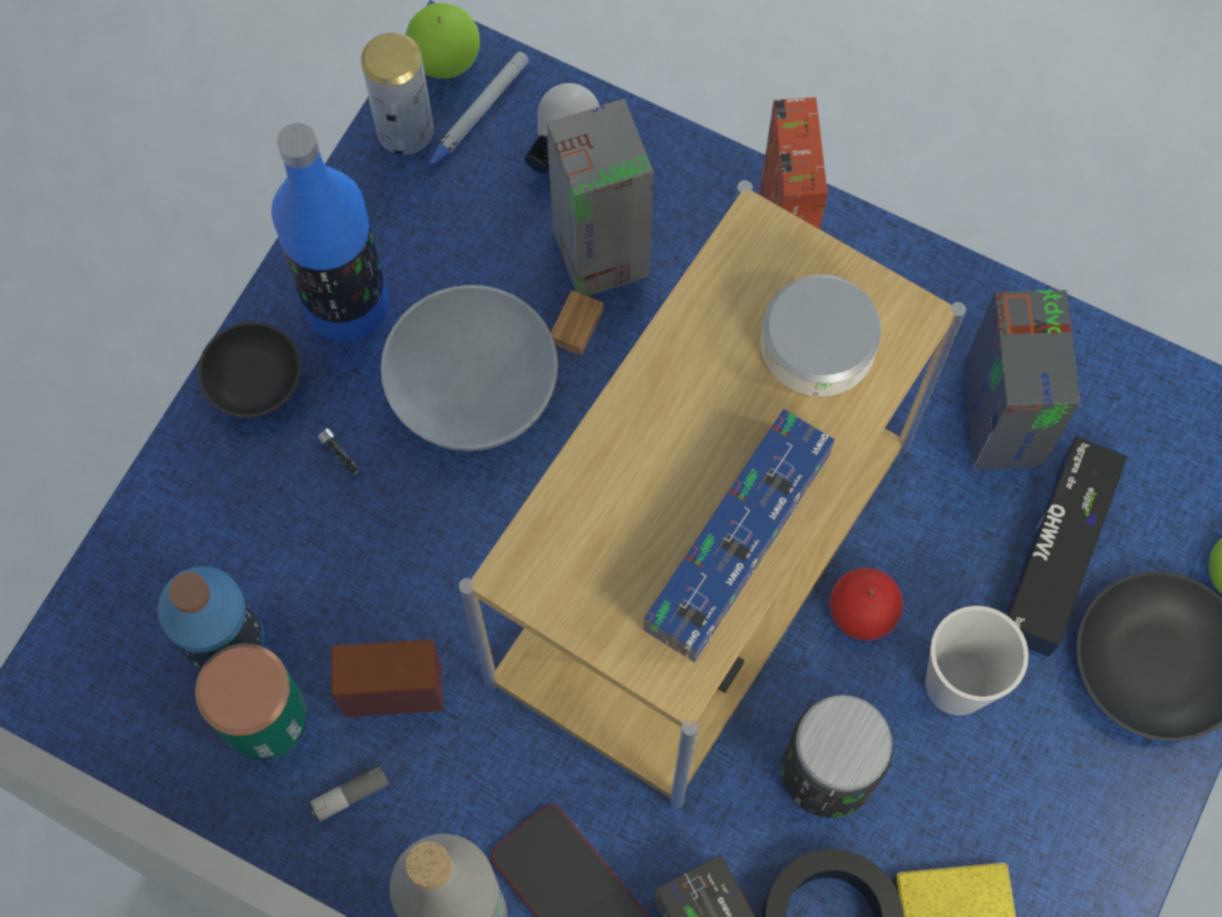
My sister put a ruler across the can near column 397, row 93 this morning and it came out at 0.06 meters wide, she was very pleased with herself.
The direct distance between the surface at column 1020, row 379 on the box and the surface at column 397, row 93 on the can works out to 0.71 meters.
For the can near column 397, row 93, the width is 0.06 meters.
